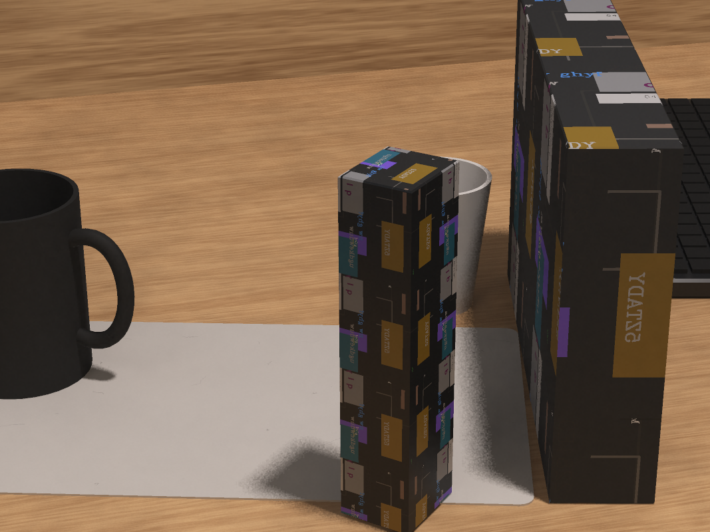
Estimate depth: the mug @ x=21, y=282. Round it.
~93 centimetres.
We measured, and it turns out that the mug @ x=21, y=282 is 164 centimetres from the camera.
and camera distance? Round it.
164 centimetres.
